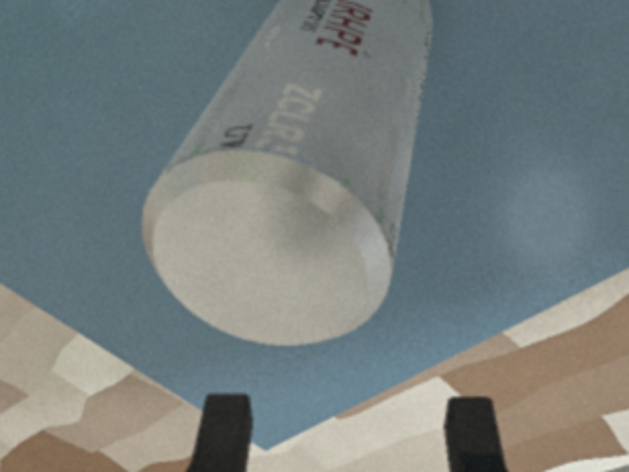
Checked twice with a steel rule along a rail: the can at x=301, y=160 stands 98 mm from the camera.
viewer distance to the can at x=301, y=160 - 98 mm
